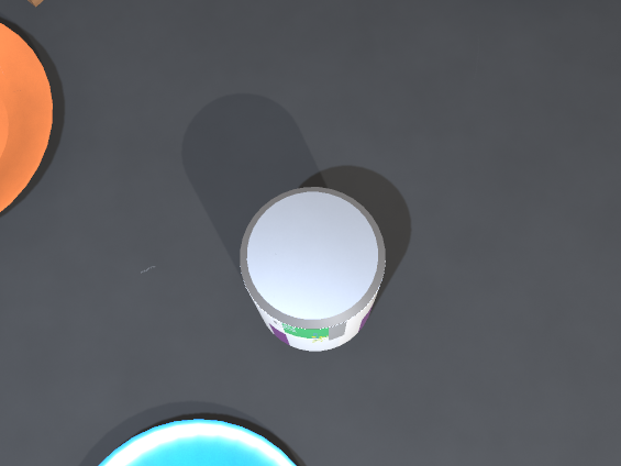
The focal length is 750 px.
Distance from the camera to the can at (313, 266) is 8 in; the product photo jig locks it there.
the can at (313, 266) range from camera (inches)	8
